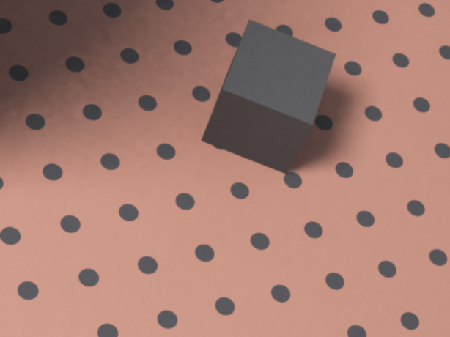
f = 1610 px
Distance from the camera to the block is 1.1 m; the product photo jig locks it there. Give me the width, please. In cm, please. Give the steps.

Distance ≈ 110.0 cm (from the question)
Edges: (224, 79), (315, 115)
Size in pixels = √((315 - 224)² + (115 - 79)²) = 98 px
Physical size = distance × size in pixels / focal length = 110.0 × 98 / 1610 = 6.7 cm
